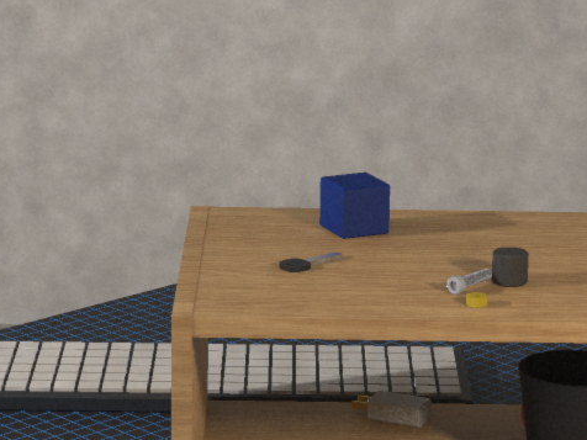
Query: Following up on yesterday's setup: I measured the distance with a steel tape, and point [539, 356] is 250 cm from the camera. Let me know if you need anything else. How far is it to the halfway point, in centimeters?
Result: 125 cm.
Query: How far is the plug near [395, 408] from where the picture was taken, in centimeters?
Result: 263 cm.
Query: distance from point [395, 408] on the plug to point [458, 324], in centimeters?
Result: 37 cm.
